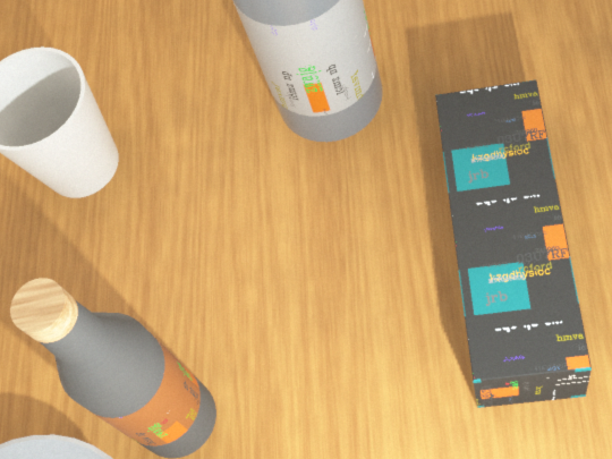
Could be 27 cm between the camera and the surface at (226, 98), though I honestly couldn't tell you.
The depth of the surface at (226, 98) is 83 cm.
